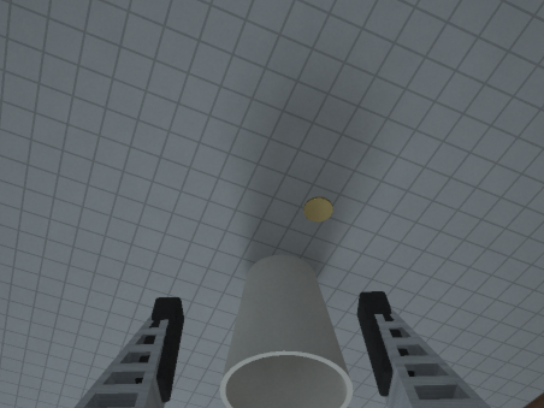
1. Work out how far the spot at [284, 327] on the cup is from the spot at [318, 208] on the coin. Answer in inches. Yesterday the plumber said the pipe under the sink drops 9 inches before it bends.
3 inches
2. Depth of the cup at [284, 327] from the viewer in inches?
9 inches
